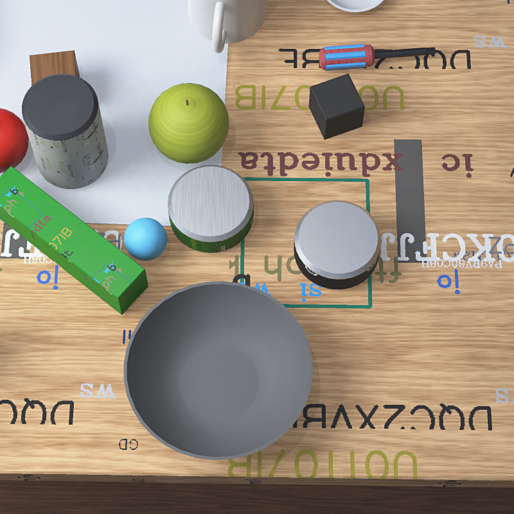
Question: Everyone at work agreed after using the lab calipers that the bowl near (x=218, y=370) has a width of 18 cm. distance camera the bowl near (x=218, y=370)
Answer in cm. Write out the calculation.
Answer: Physical span ≈ 18.0 cm, as given
Edge pixels: (123, 370), (312, 370)
Apparent span = 312 - 123 = 189 px
Focal length ≈ 1420 px
Depth = focal length × physical span / apparent span = 1420 × 18.0 / 189 = 135.2 cm
